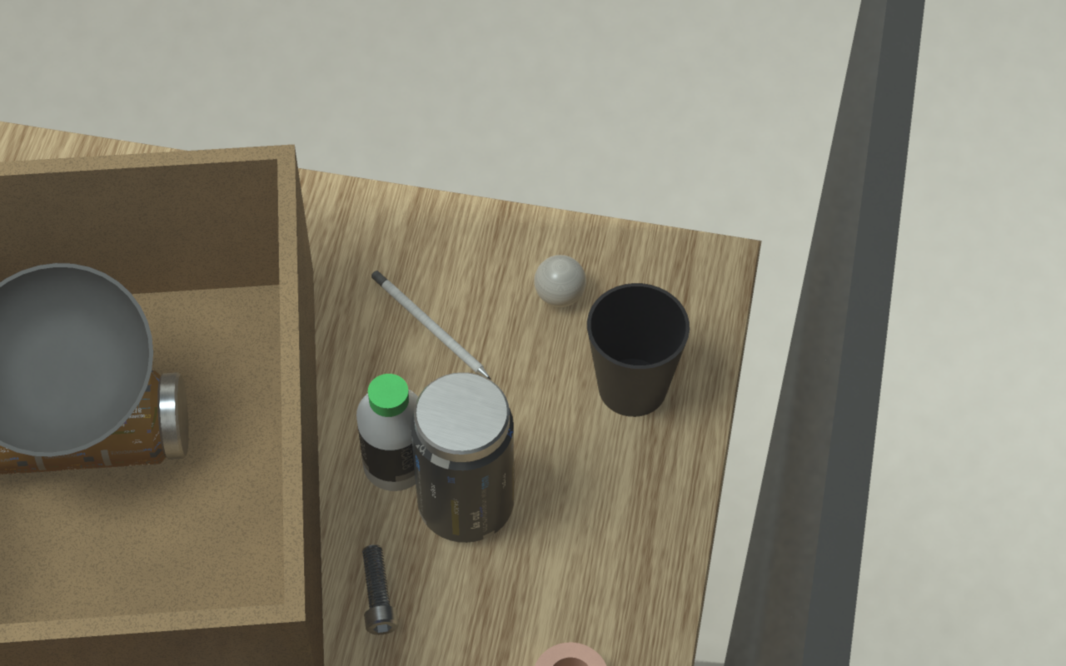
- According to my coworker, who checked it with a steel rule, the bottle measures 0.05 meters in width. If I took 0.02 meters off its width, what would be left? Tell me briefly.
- It works out to 0.03 meters.
